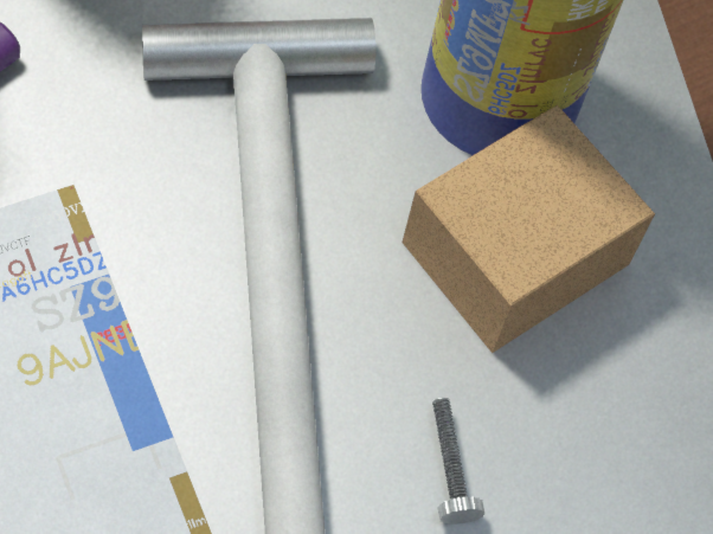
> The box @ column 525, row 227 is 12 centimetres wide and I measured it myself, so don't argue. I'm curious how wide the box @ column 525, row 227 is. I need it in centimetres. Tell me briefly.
The answer is 12 cm.
